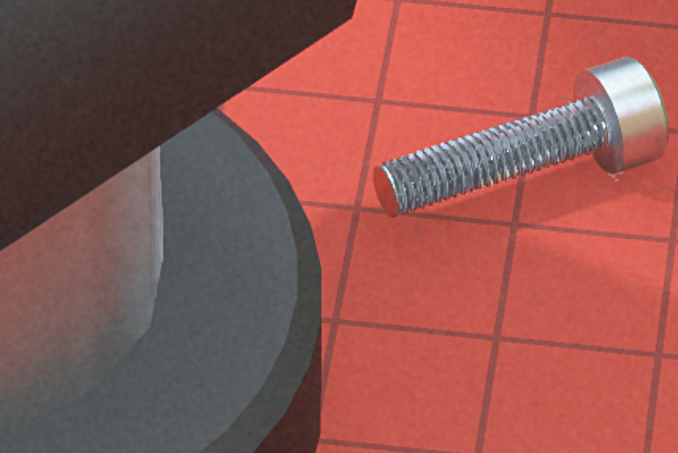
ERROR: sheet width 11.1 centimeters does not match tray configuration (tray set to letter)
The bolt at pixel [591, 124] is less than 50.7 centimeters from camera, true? No
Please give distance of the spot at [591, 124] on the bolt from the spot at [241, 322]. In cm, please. 9.4 centimeters
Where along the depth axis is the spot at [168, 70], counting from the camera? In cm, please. 65.5 centimeters
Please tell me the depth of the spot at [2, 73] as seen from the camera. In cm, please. 63.1 centimeters
